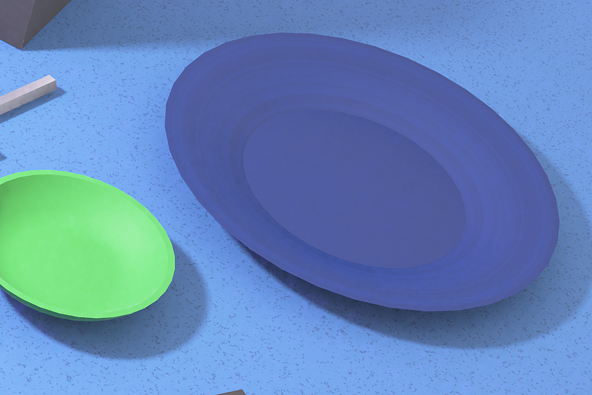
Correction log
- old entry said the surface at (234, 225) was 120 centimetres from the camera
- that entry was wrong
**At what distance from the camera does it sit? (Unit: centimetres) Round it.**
approximately 101 centimetres

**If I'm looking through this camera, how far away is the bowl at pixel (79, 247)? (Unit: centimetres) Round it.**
approximately 99 centimetres

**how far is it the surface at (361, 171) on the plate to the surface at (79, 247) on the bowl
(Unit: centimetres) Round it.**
approximately 17 centimetres

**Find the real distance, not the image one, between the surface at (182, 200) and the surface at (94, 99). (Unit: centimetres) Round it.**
approximately 7 centimetres

